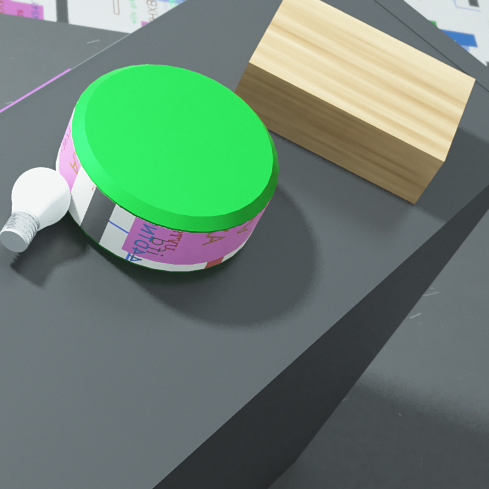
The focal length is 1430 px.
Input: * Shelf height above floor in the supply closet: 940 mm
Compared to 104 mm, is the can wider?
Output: No.
